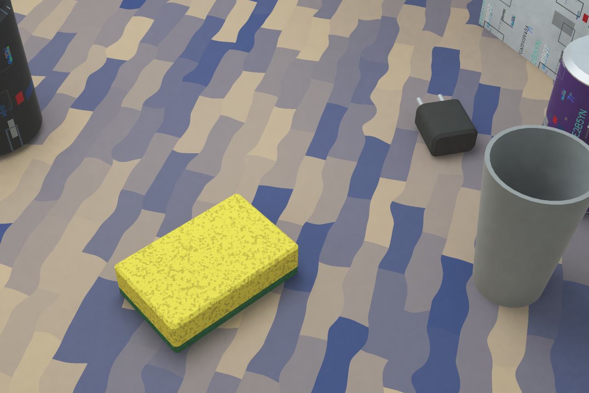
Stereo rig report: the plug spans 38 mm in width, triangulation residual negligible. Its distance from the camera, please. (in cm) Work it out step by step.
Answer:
Real span ≈ 3.8 cm (your figure)
Edges: (421, 135), (465, 112)
Span in the image = √((465 - 421)² + (135 - 112)²) = 50 px
Focal length ≈ 830 px
Depth = focal length × real span / span in the image = 830 × 3.8 / 50 = 63.1 cm
